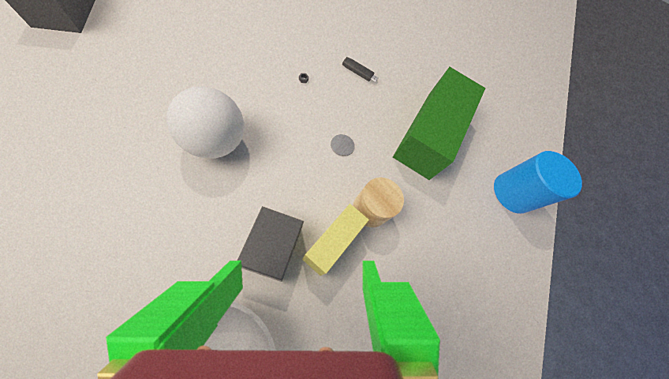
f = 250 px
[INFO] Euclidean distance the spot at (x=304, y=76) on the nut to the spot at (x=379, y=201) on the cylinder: 17 centimeters
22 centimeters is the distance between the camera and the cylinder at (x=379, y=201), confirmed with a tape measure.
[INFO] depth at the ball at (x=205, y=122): 20 centimeters
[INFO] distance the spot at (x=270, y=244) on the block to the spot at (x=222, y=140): 9 centimeters
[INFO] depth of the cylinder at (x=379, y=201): 22 centimeters
